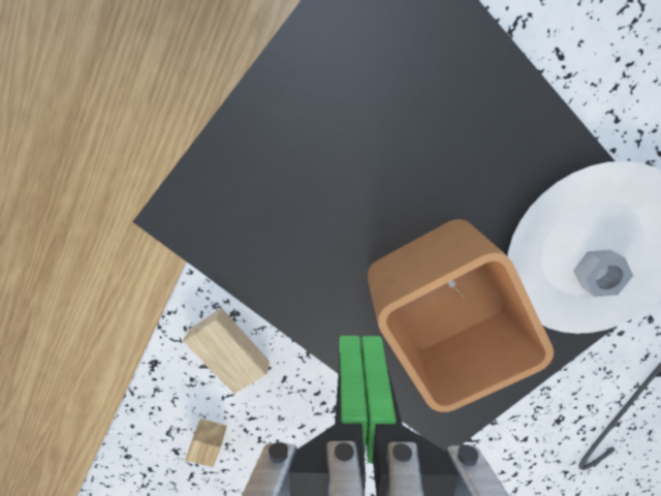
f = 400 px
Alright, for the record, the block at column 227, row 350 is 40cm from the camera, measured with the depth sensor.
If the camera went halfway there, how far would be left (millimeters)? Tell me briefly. Going by the figure you gave, it's 200 millimetres.
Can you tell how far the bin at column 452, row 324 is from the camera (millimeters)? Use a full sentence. Measured from the camera, the bin at column 452, row 324 is 415 millimetres away.
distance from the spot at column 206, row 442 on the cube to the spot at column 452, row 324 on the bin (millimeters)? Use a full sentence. From the spot at column 206, row 442 on the cube to the spot at column 452, row 324 on the bin it is 290 millimetres.
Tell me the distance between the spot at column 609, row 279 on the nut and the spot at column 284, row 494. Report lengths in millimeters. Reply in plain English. Straight-line distance, the spot at column 609, row 279 on the nut to the spot at column 284, row 494: 409 millimetres.
